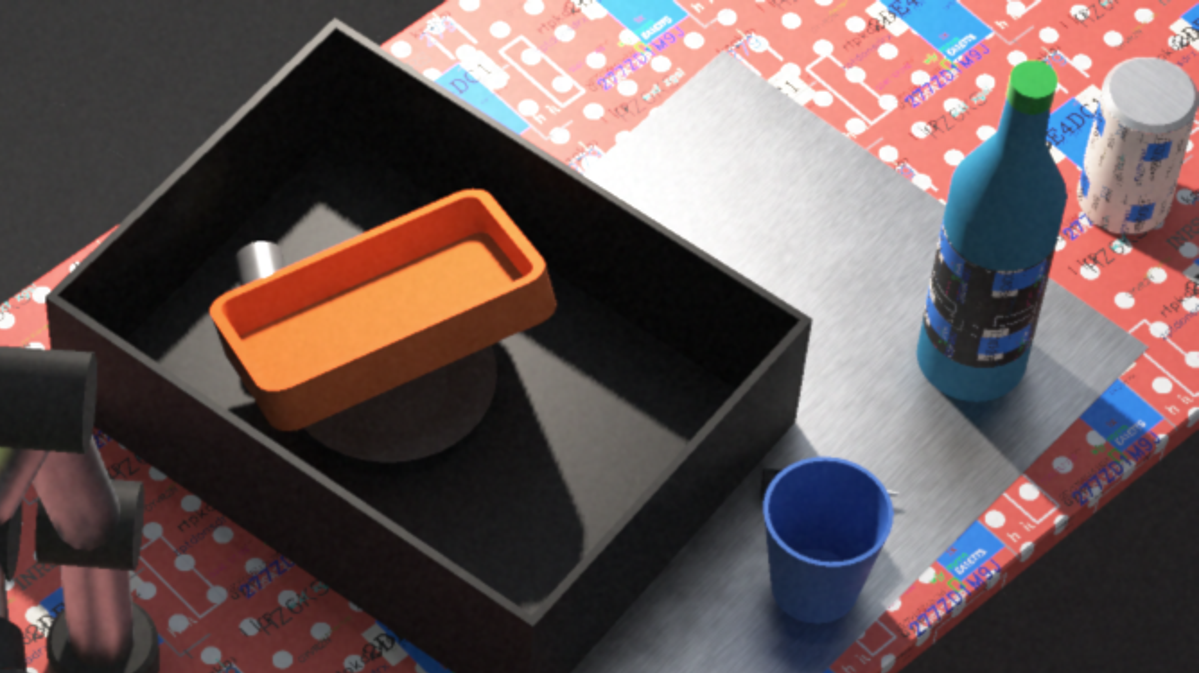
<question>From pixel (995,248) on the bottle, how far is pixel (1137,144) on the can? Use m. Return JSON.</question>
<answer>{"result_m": 0.19}</answer>
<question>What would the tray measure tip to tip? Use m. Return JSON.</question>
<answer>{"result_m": 0.21}</answer>
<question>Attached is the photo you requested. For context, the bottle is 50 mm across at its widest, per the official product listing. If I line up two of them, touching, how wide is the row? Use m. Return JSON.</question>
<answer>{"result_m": 0.1}</answer>
